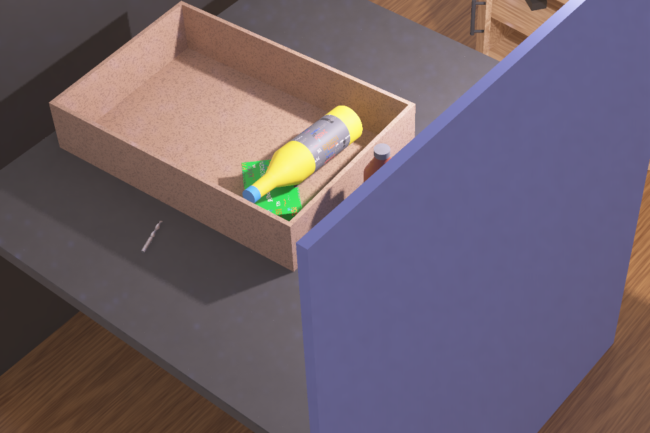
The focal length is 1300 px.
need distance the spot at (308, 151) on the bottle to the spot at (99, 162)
Roughly 44 centimeters.

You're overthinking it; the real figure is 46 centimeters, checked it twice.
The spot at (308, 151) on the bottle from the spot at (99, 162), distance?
It's 46 centimeters.

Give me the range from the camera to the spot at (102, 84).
280 centimeters from the camera.

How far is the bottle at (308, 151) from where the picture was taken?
Depth: 258 centimeters.

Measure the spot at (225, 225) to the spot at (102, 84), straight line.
I get 48 centimeters.

